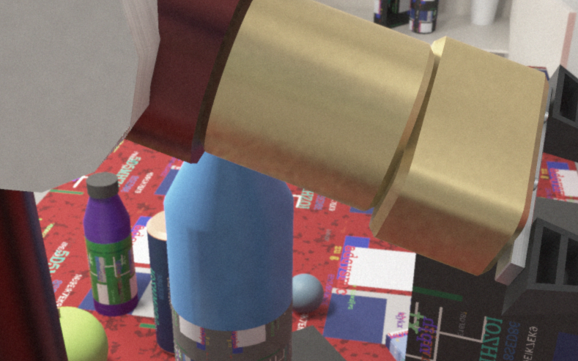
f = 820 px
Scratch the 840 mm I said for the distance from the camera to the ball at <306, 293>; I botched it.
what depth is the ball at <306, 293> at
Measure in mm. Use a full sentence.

Measured from the camera, the ball at <306, 293> is 805 mm away.

